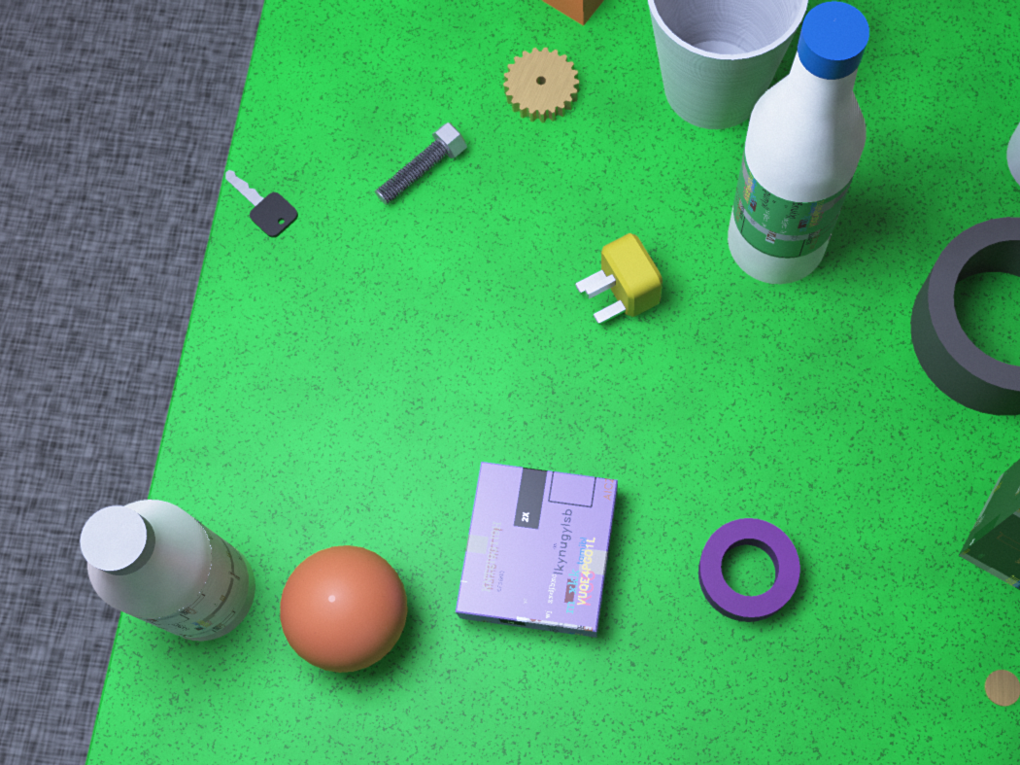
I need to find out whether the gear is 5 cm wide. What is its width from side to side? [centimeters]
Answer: 4.6 cm
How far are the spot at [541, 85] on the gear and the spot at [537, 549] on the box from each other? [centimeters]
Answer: 29.4 cm
